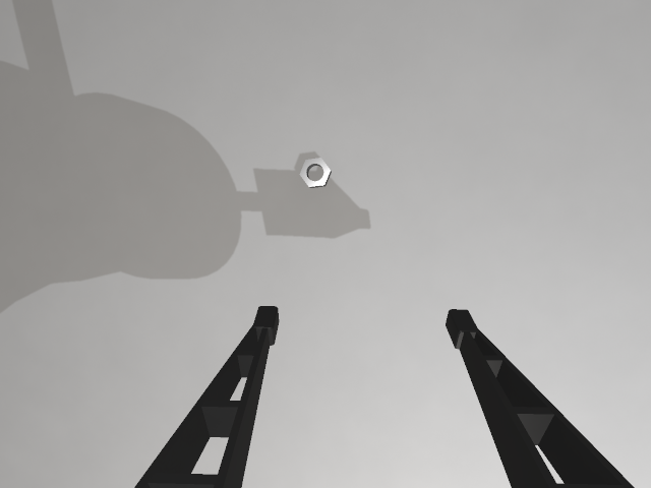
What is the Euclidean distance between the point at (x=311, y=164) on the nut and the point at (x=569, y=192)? 17.9 centimetres
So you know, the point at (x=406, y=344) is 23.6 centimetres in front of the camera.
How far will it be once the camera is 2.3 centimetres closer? 21.3 centimetres
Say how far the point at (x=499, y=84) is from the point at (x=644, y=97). 8.8 centimetres
